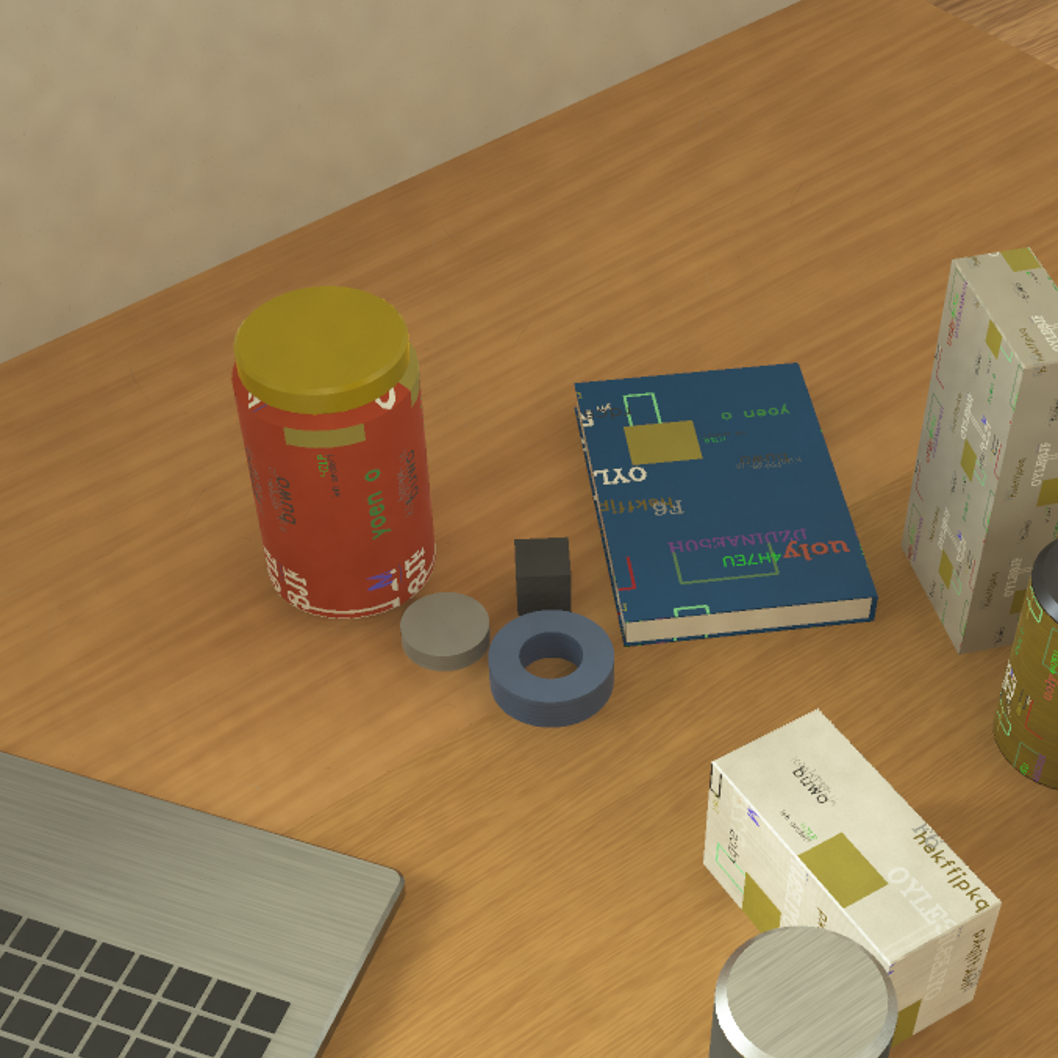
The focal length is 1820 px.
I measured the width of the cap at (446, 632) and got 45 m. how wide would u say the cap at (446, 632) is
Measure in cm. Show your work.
45 m can't be right, so I'll go by the picture.
Distance from the camera ~ 92.6 cm
Endpoints: (400, 632), (488, 632)
Apparent span = 488 - 400 = 88 px
Actual span = distance from the camera * apparent span / focal length = 92.6 * 88 / 1820 = 4.5 cm
